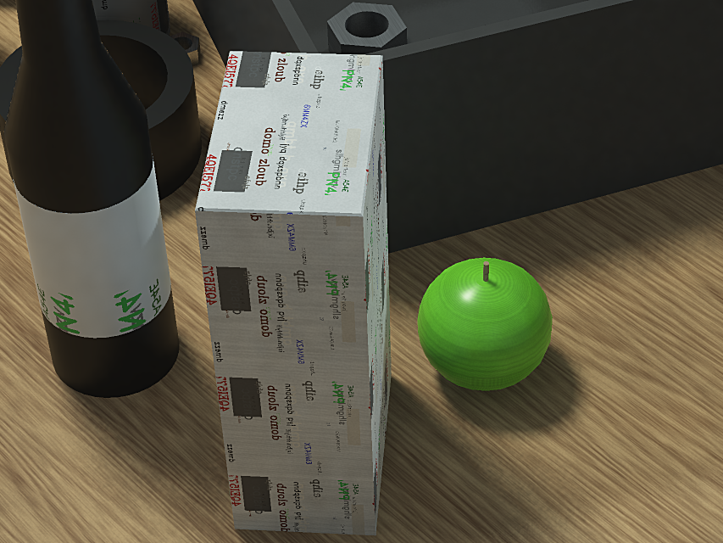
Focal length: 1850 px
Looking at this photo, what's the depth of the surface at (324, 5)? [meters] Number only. 1.063
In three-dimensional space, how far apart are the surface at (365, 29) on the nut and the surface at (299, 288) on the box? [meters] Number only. 0.37
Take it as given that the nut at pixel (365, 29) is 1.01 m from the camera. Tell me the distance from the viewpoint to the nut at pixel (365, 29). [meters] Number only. 1.01
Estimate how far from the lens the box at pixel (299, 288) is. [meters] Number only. 0.676
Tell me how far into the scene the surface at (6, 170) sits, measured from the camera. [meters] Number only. 0.951
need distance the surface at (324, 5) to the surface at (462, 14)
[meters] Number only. 0.078
